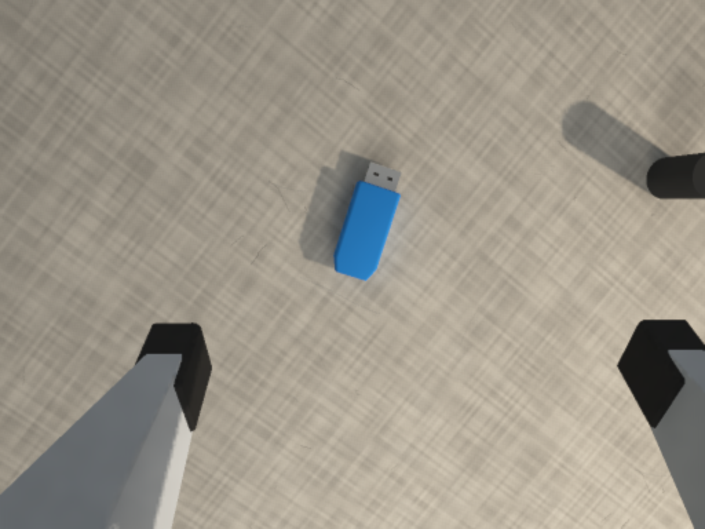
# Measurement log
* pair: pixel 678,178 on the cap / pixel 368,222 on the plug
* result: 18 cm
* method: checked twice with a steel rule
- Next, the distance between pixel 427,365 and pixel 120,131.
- Around 22.9 cm.
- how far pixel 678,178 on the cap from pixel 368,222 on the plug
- 18 cm.
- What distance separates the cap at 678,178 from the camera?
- Around 28.1 cm.
